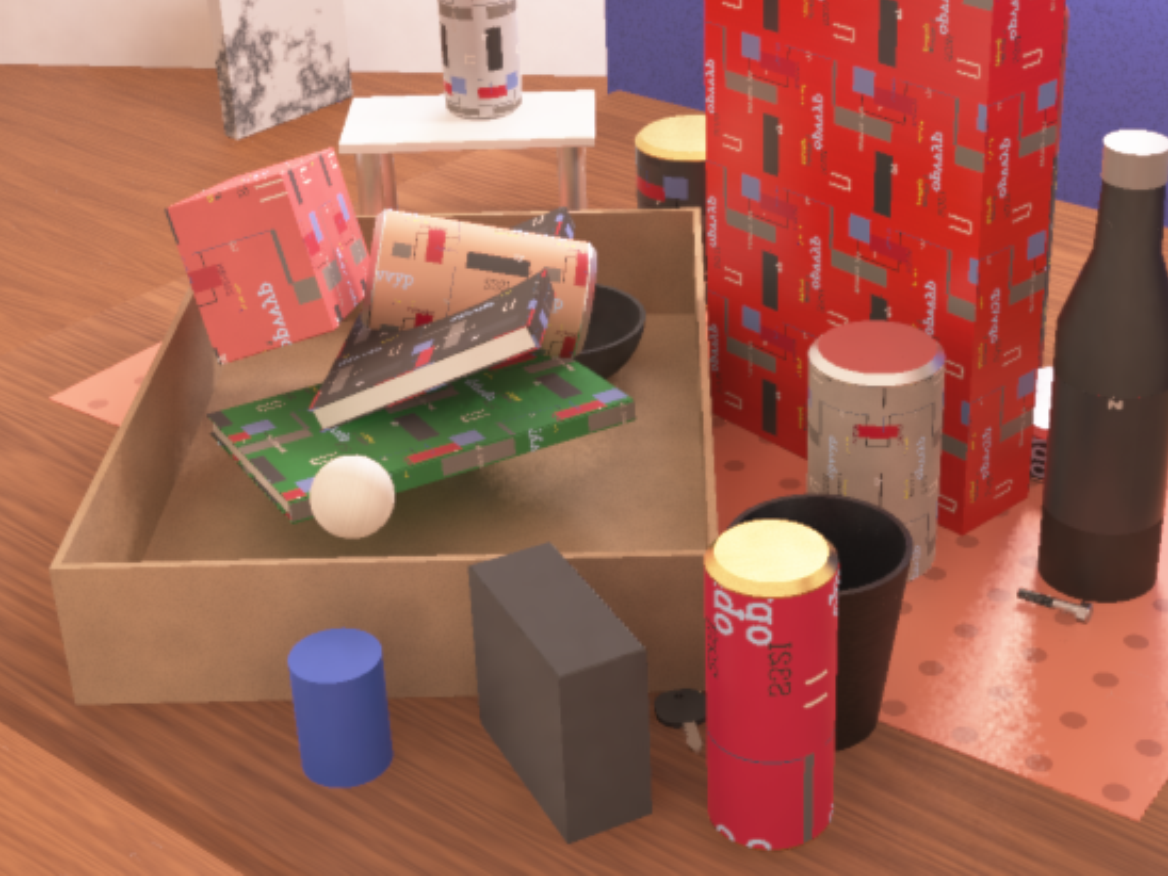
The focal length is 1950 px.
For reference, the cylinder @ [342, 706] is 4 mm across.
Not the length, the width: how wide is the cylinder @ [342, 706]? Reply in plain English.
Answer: About 4 centimetres, going by the photo. Is 4 mm a typo?
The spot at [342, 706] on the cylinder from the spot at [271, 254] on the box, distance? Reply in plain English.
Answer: roughly 27 centimetres
